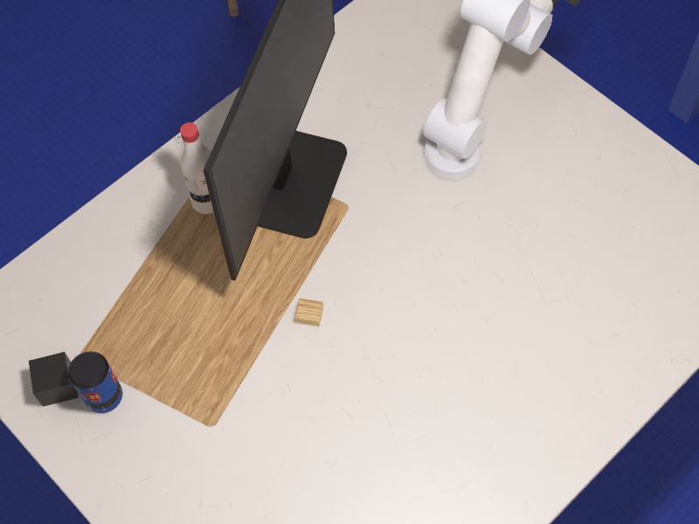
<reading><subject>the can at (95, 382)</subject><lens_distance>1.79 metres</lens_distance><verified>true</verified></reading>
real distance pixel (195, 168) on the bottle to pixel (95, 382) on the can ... 0.41 metres
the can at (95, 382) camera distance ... 1.79 metres
